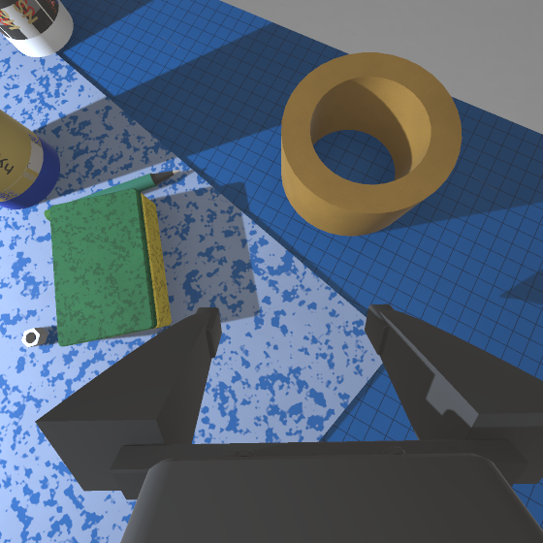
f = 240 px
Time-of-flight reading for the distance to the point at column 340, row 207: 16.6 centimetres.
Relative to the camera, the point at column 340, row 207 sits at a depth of 16.6 centimetres.
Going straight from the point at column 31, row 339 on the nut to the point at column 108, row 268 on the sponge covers 10.9 centimetres.
